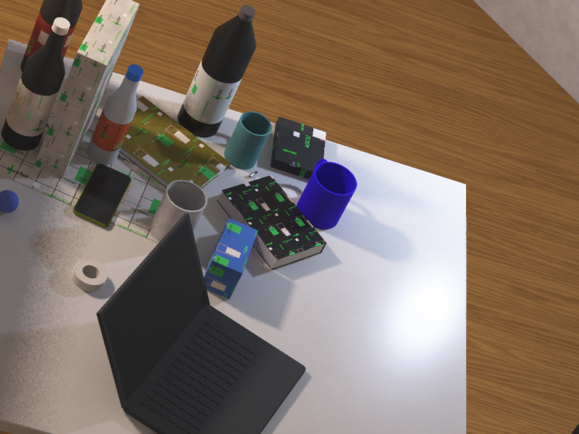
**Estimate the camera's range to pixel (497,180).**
~572 cm.

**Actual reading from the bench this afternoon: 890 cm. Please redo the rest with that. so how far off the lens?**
890 cm.

